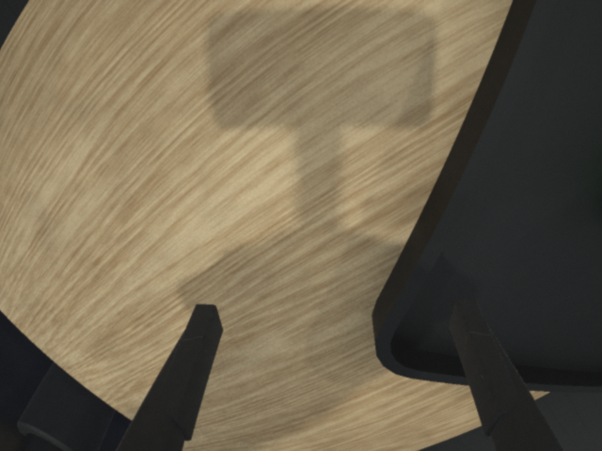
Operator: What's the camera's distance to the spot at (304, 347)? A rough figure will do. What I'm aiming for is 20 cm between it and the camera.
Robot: Roughly 16 cm from the viewpoint.
